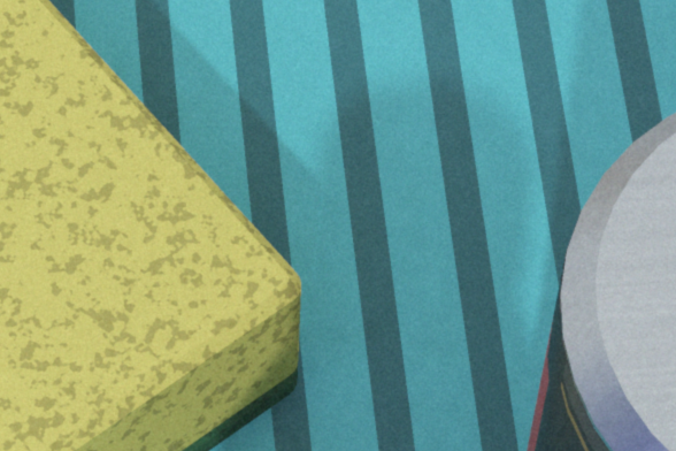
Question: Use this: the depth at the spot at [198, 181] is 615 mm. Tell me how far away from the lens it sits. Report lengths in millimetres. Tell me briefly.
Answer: The depth of the spot at [198, 181] is 615 mm.

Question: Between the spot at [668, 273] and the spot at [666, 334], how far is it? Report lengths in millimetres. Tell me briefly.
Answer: Straight-line distance, the spot at [666, 334] to the spot at [668, 273]: 12 mm.

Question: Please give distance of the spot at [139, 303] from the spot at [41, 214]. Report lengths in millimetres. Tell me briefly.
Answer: The straight-line distance between the spot at [139, 303] and the spot at [41, 214] is 30 mm.

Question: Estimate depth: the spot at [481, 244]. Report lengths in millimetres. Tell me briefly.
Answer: The spot at [481, 244] is at a depth of 663 mm.

